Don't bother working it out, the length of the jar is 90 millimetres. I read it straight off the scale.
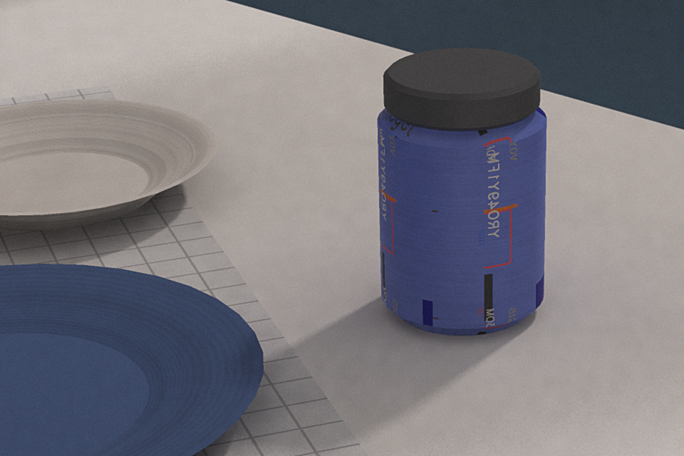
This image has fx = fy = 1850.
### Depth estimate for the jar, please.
550 millimetres.

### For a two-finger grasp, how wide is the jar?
51 millimetres

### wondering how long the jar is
90 millimetres end to end.

